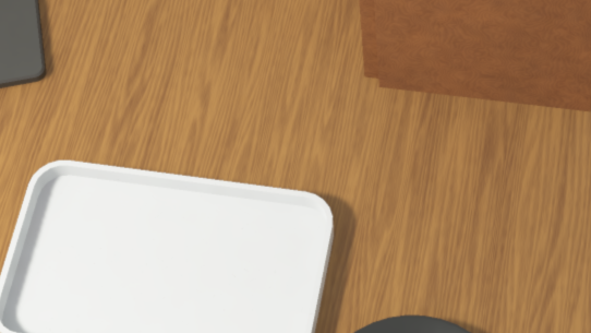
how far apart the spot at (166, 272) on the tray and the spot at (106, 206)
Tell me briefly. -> I get 0.08 metres.
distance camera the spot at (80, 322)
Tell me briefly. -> Estimated at 1.39 metres.
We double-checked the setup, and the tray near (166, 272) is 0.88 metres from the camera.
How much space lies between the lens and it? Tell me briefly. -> The camera is 0.88 metres from the tray near (166, 272).
